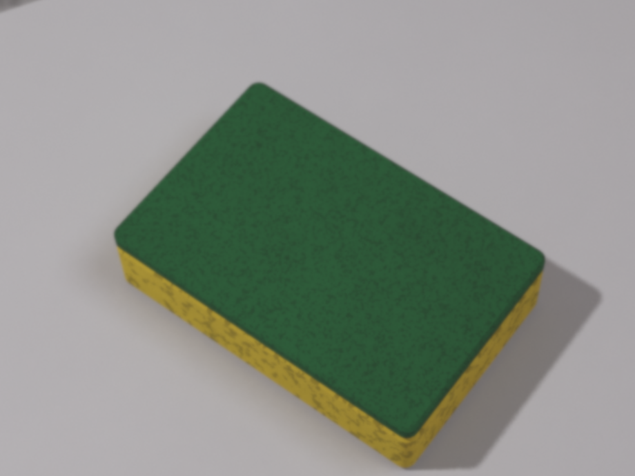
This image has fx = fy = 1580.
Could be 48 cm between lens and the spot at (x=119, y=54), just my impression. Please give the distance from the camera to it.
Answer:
Looks like 54.6 cm.
